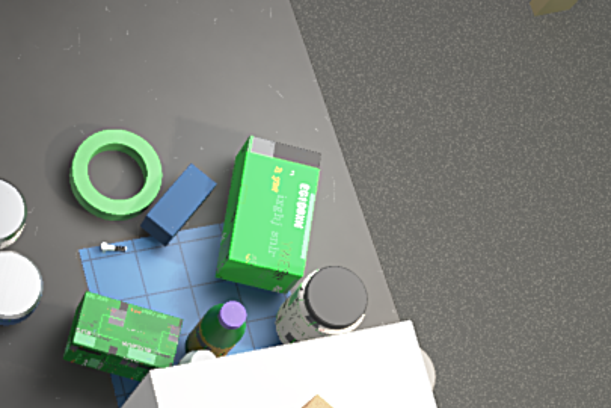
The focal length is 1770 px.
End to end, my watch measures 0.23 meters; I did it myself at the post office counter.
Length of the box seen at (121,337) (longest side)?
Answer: ~0.12 meters
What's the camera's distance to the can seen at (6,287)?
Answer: ~2.09 meters
